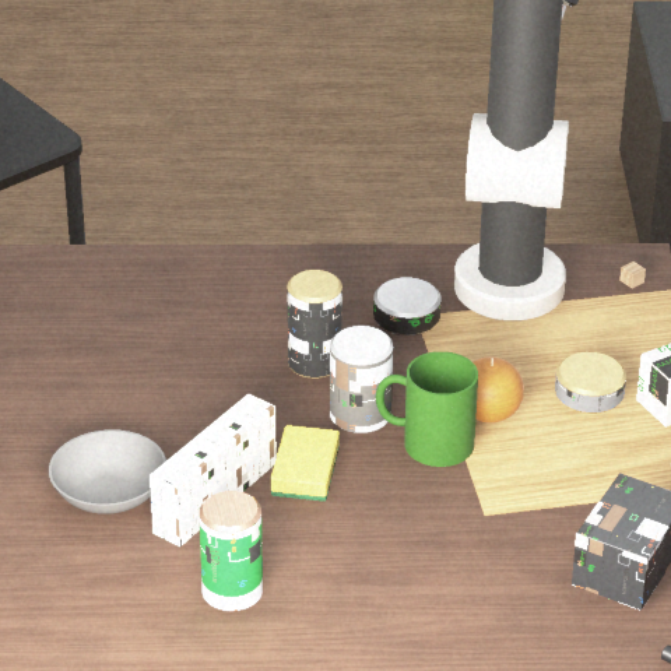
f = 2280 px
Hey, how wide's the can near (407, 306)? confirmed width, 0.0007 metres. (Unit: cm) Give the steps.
0.0007 metres can't be right, so I'll go by the picture.
Depth ~ 285.5 cm
Edge pixels: (373, 306), (439, 306)
Size in the image = 439 - 373 = 66 px
Actual size = depth * size in the image / focal length = 285.5 * 66 / 2280 = 8.3 cm
